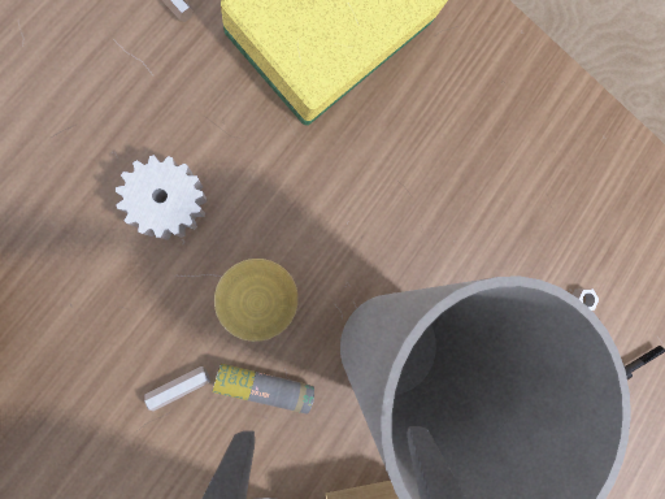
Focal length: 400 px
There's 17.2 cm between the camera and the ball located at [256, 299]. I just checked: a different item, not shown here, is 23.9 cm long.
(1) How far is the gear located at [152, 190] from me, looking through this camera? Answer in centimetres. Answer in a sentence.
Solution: The scene depth at the gear located at [152, 190] is 18.6 cm.
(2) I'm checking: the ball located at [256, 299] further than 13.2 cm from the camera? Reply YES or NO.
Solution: YES
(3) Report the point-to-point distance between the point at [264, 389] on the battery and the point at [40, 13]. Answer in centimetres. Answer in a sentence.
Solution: The distance from the point at [264, 389] on the battery to the point at [40, 13] is 21.7 cm.
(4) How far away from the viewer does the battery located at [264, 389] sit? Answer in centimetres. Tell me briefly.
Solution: The depth of the battery located at [264, 389] is 19.6 cm.
